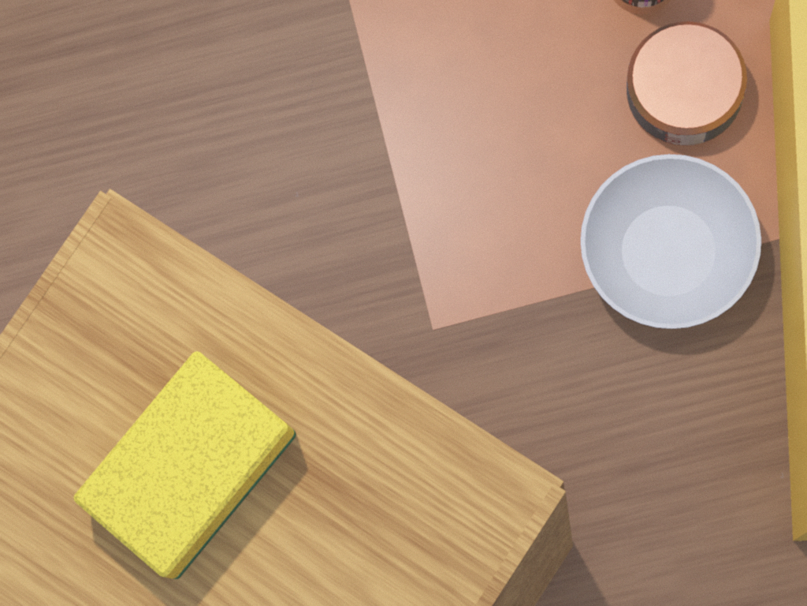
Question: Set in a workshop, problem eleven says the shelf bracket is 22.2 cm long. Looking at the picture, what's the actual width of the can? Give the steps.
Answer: Depth ~ 127.0 cm
Endpoints: (627, 77), (746, 89)
Size in pixels = sqrt((746 - 627)**2 + (89 - 77)**2) = 120 px
Focal length ~ 1780 px
Physical size = depth * size in pixels / focal length = 127.0 * 120 / 1780 = 8.6 cm
